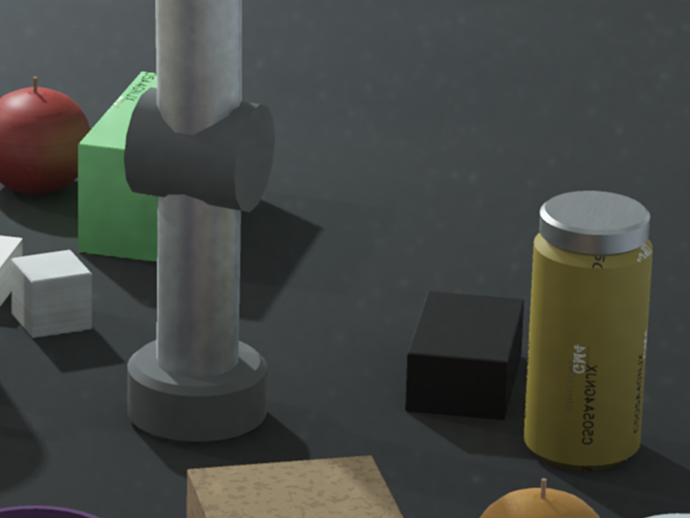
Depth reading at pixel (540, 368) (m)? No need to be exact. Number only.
2
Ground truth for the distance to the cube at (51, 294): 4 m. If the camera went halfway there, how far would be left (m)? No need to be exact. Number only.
2
